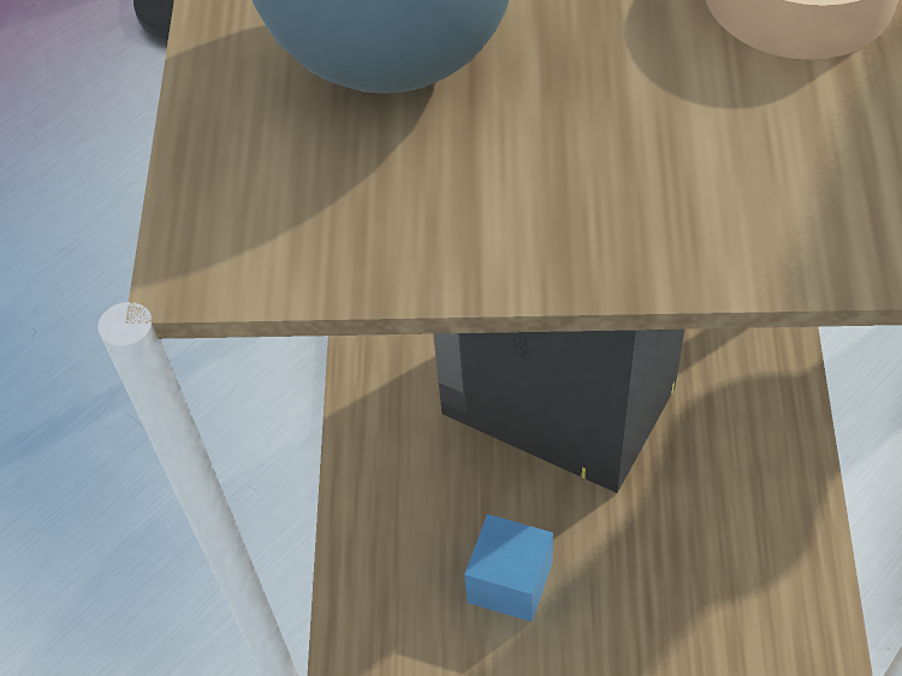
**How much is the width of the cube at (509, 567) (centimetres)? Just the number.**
3.2

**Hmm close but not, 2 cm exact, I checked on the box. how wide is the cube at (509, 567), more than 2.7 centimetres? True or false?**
false

